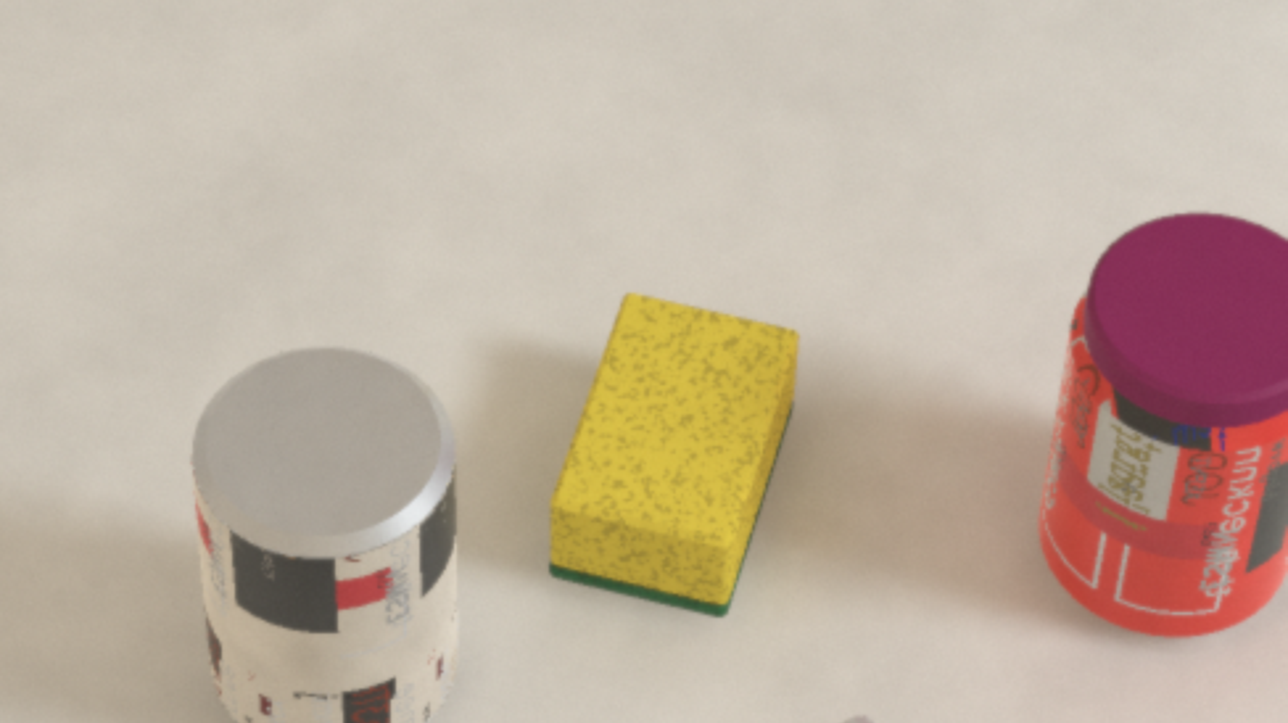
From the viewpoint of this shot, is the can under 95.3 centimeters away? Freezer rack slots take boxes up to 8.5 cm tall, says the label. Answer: No.
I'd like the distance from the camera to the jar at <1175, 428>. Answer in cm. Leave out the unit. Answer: 122
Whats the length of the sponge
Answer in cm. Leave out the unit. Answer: 9.2
